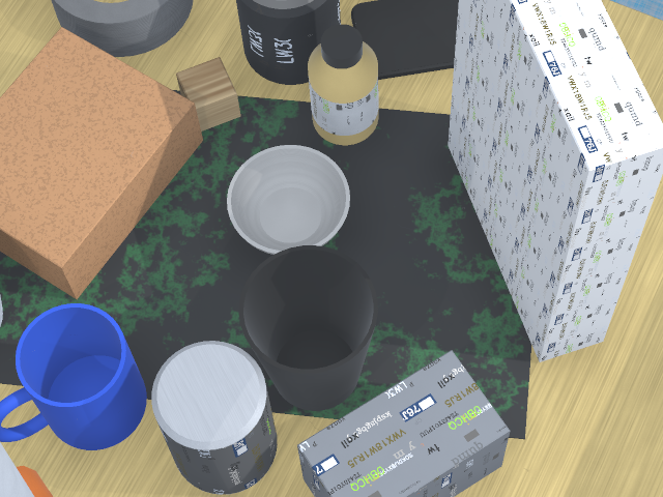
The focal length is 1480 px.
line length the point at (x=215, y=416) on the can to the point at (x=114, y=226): 212 millimetres.
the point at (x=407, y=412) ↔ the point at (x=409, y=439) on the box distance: 18 millimetres.
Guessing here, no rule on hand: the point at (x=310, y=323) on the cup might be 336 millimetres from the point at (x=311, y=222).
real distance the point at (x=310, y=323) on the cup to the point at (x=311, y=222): 87 millimetres.
